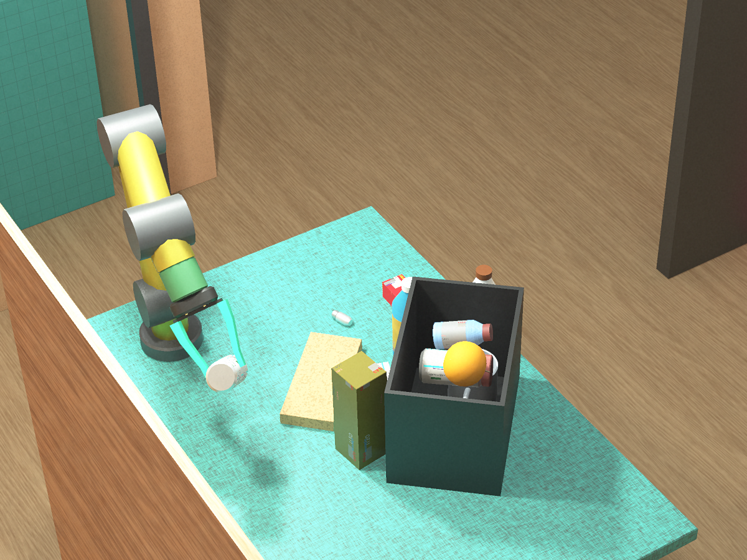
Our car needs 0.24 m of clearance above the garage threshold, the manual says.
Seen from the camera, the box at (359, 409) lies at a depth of 2.9 m.
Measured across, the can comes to 0.06 m.
